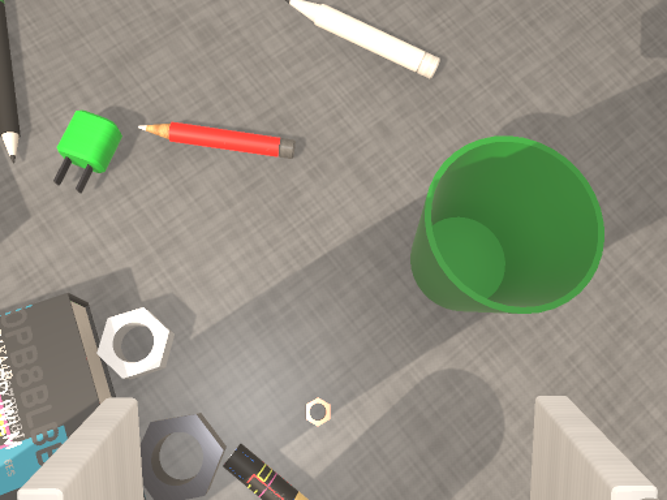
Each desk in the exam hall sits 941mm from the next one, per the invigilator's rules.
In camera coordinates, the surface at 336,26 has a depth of 356mm.
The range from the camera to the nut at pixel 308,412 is 301mm.
